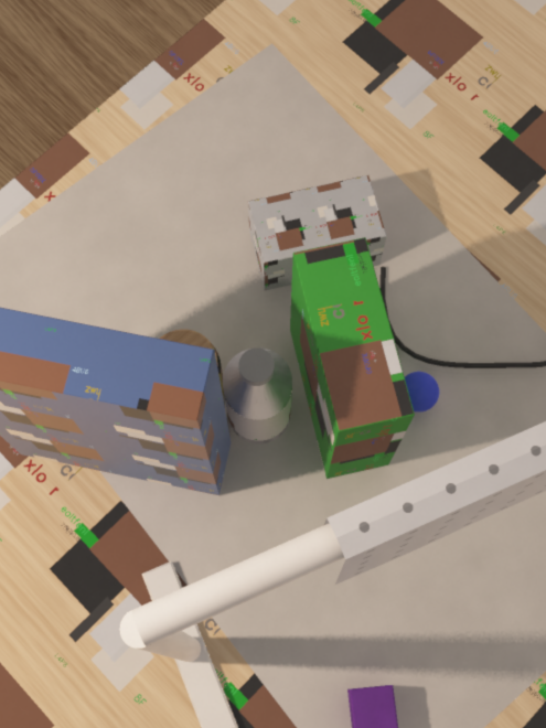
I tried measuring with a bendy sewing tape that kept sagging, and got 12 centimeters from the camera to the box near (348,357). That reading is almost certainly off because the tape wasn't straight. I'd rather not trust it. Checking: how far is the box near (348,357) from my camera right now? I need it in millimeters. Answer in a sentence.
The z-distance from the camera to the box near (348,357) is 879 mm.
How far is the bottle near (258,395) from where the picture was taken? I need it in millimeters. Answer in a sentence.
The bottle near (258,395) sits 940 mm from the camera.
